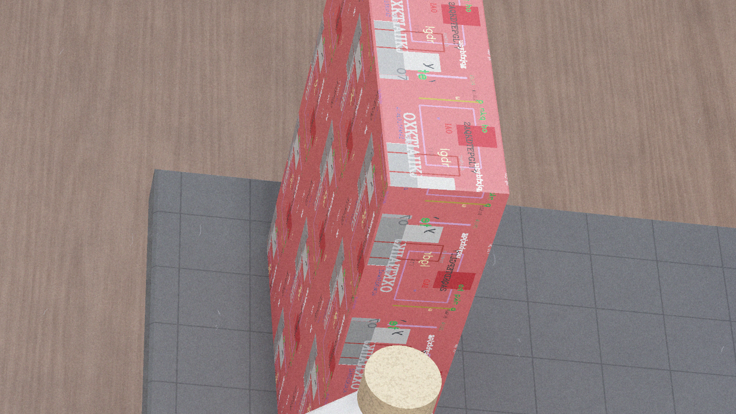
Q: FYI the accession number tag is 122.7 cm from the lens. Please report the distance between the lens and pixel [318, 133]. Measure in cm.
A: It's about 135.9 cm away.
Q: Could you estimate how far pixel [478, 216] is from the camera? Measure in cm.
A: That's 119.9 cm.
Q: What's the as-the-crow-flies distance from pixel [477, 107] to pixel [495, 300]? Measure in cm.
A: My estimate is 30.3 cm.
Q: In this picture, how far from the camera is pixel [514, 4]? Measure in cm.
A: 299.9 cm or so.
